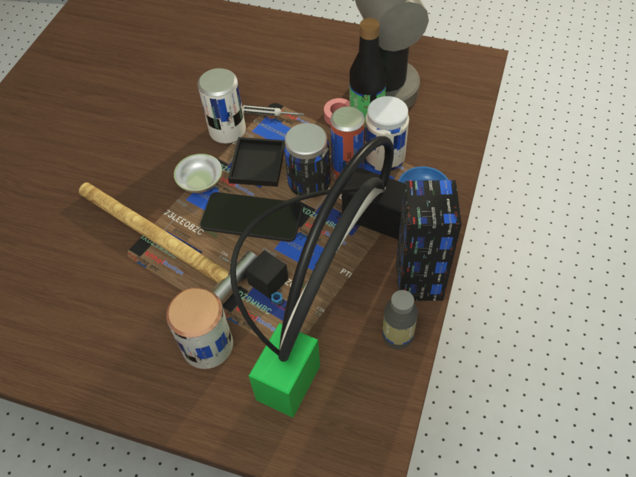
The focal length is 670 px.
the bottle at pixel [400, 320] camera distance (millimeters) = 901
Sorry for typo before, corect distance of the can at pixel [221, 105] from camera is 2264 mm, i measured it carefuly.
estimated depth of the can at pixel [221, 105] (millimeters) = 2264
